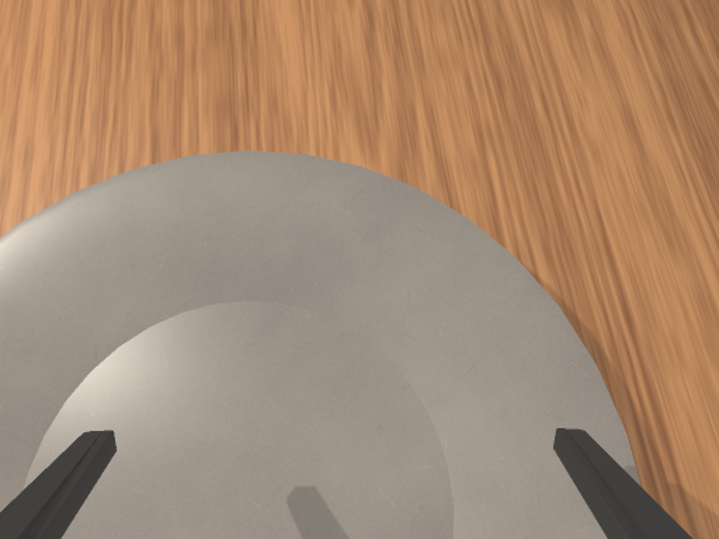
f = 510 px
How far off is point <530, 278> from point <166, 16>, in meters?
About 0.161 m apart.
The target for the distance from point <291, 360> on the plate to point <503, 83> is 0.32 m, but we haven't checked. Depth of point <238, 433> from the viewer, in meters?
The depth is 0.136 m.
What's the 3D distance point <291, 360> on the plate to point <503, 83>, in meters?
0.12 m or so.
